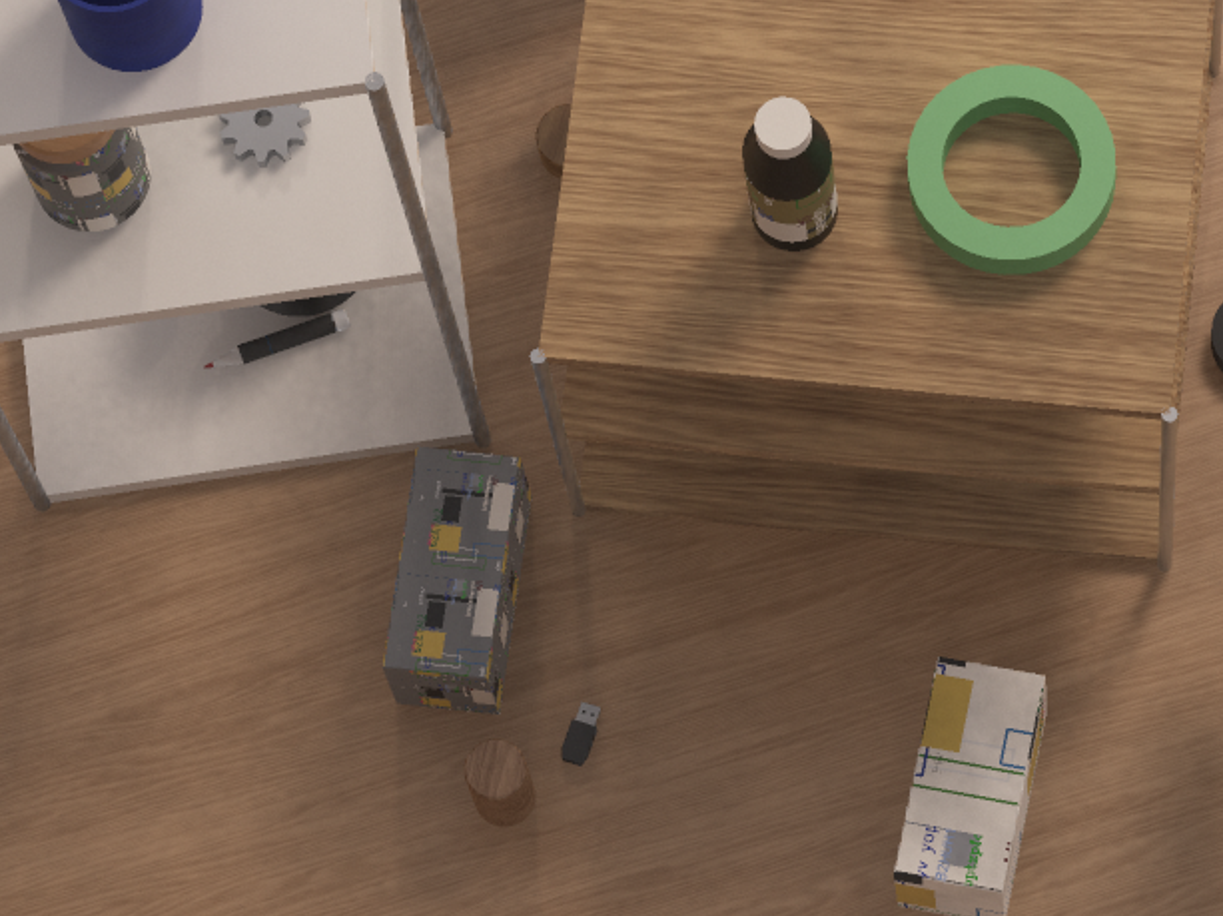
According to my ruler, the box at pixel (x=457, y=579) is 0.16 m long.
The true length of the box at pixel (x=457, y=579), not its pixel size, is 0.16 m.
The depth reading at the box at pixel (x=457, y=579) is 3.8 m.
